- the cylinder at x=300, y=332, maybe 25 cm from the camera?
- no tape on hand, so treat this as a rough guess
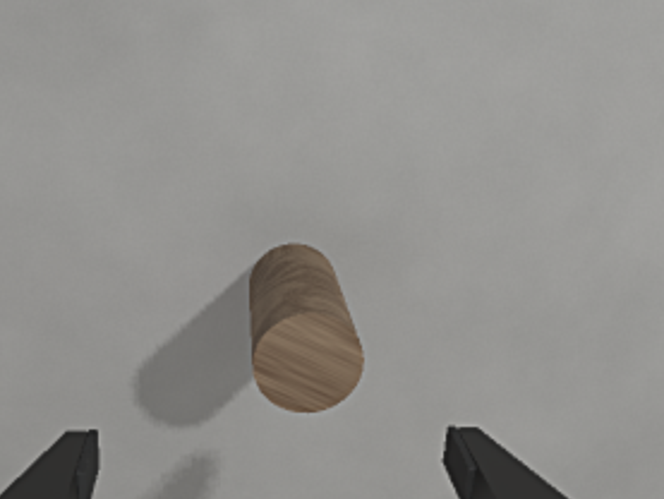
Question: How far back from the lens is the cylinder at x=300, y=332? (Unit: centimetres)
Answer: 18.1 cm

